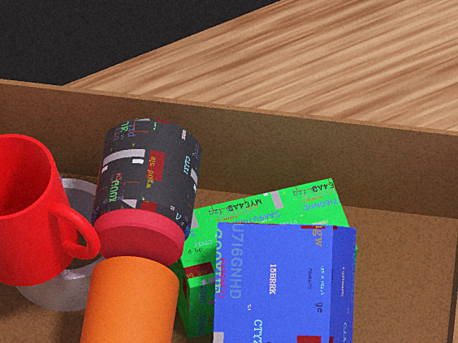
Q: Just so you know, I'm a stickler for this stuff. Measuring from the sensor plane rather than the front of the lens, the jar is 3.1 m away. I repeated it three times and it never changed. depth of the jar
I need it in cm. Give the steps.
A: Depth = 310.0 cm (your figure)
Answer: 310.0 cm
